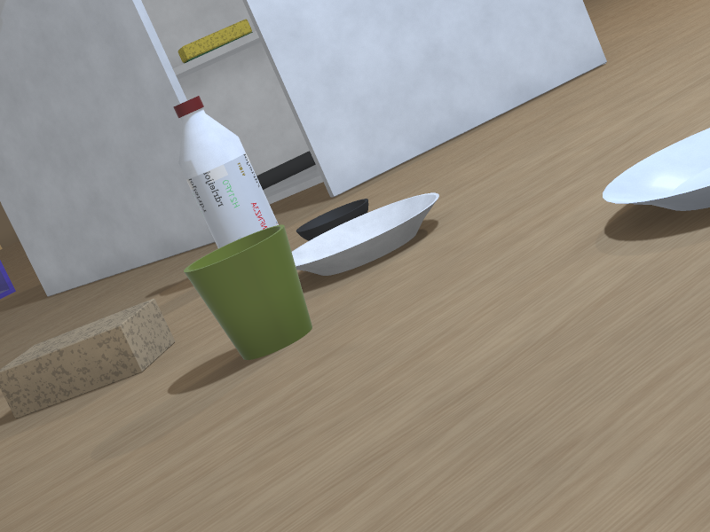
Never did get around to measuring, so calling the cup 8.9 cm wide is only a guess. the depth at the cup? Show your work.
Real size ≈ 6.5 cm
Edges: (214, 314), (298, 276)
Apparent size = √((298 − 214)² + (314 − 276)²) = 92 px
Focal length ≈ 1240 px
Distance = focal length × real size ÷ apparent size = 1240 × 6.5 ÷ 92 = 87.6 cm
